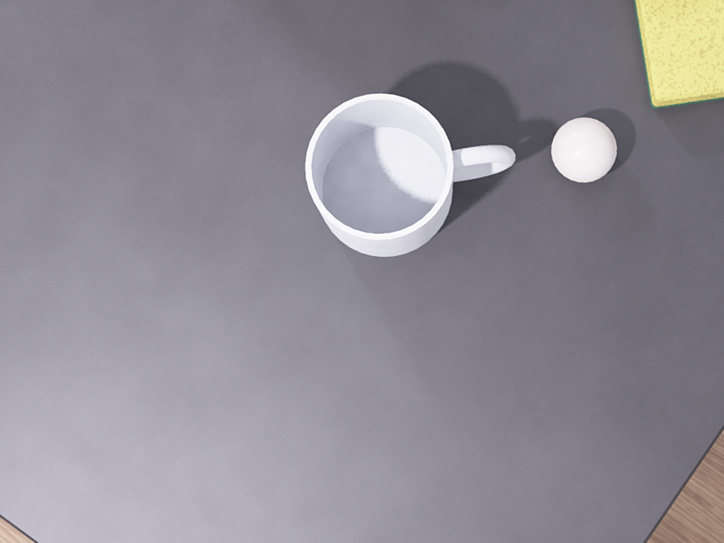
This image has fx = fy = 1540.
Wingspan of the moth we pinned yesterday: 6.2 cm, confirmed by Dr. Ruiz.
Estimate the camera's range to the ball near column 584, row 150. 88.9 cm.
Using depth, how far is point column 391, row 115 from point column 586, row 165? 11.7 cm.
